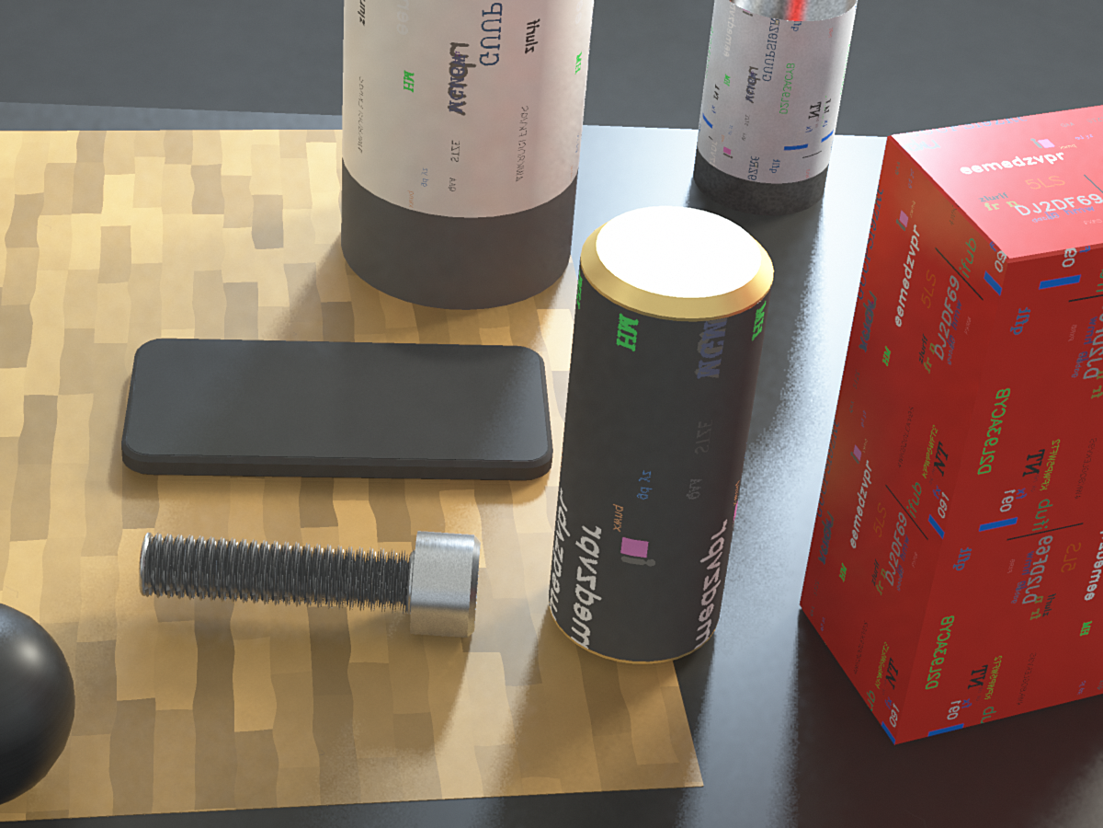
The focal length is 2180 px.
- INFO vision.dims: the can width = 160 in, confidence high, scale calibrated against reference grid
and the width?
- It looks closer to 2 in, so I'd double-check that 160 in.
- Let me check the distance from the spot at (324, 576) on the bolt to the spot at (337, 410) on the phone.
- 3.9 in
